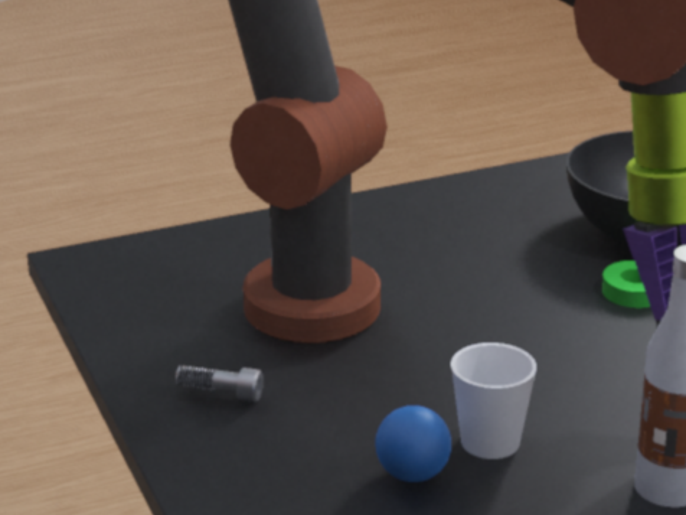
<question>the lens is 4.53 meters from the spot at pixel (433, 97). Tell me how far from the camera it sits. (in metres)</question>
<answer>4.53 meters from the camera.</answer>
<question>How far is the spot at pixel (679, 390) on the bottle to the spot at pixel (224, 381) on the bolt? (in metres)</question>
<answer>Straight line: 0.44 meters.</answer>
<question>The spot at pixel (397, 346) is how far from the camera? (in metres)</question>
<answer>It's 1.7 meters away.</answer>
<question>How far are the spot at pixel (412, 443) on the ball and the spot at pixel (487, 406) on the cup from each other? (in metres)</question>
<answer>I get 0.08 meters.</answer>
